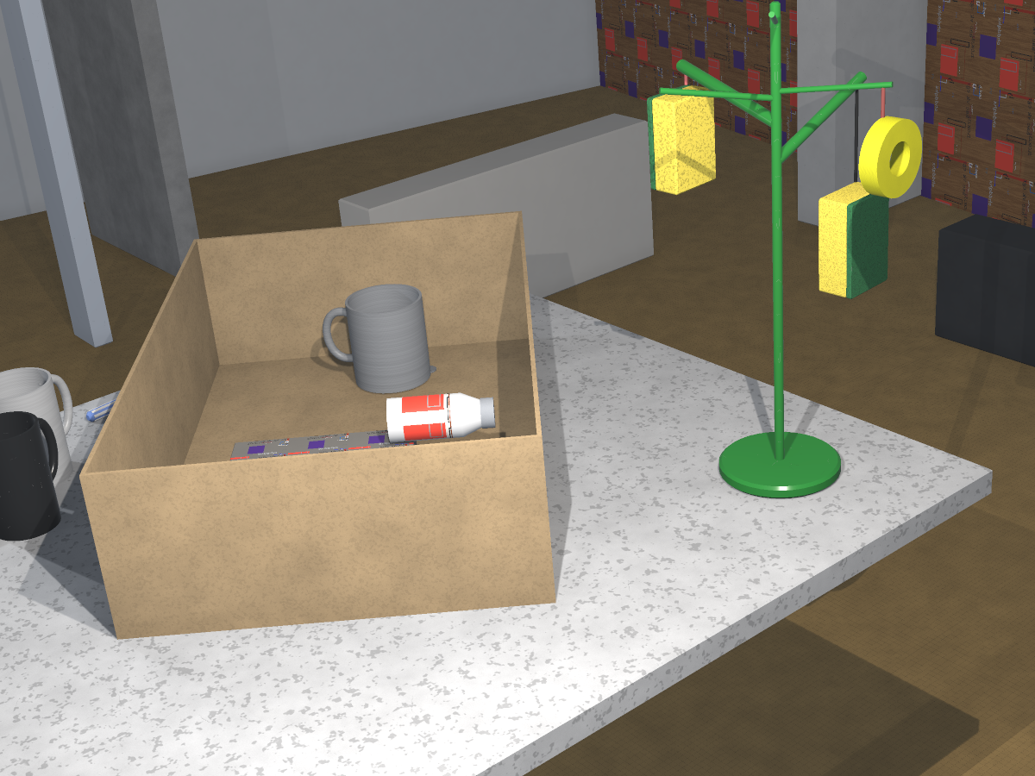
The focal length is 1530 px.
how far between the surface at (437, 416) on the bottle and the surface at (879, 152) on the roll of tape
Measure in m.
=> 0.48 meters
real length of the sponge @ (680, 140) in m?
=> 0.1 meters
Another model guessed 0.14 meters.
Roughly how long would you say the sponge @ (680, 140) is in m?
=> 0.1 meters
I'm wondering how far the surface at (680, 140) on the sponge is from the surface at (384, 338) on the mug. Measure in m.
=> 0.45 meters
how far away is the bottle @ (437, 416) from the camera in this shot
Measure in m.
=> 1.47 meters
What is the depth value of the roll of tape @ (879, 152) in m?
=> 1.34 meters
